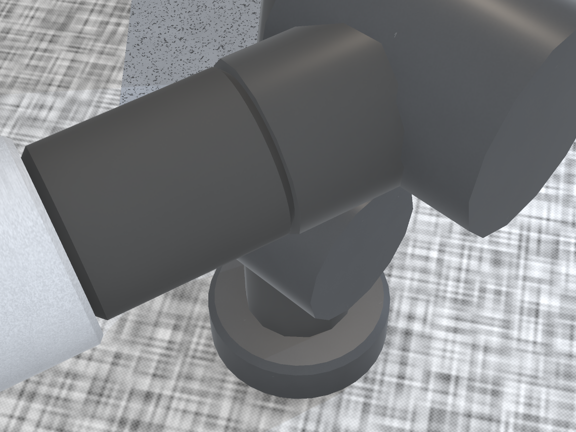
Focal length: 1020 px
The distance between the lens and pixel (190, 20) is 82.4 centimetres.
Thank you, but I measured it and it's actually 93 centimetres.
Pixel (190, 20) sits 93 centimetres from the camera.
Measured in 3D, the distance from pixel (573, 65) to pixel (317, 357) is 33.8 centimetres.
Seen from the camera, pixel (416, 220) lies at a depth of 78.1 centimetres.
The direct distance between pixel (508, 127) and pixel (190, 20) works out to 62.2 centimetres.
